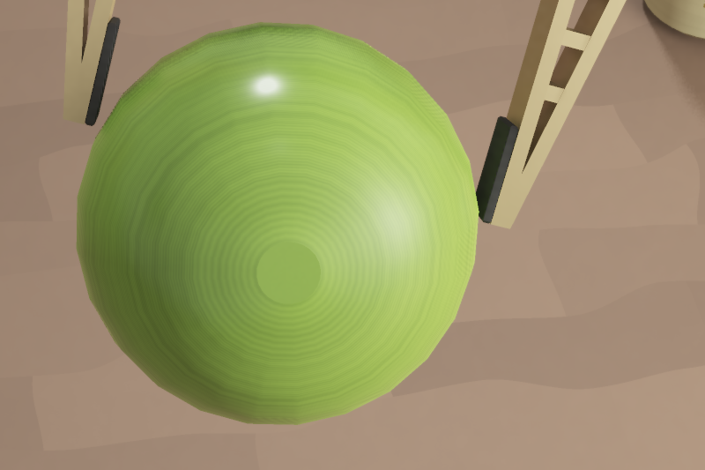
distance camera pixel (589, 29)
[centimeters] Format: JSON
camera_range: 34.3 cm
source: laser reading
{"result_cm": 34.3}
